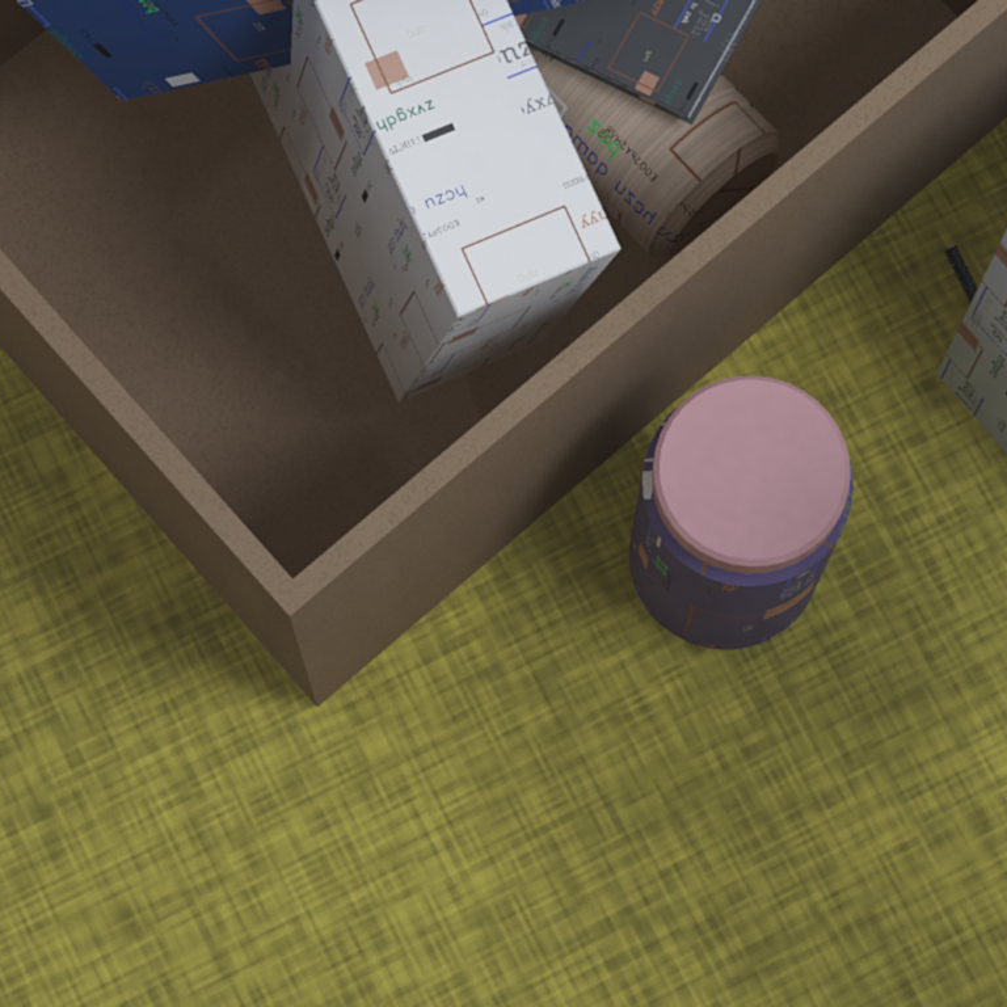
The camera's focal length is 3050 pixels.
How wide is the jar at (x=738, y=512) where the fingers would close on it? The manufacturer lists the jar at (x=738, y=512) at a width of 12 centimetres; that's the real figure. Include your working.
Actual size = 12.0 cm, as given
No estimate is needed, so the answer is 12.0 cm.
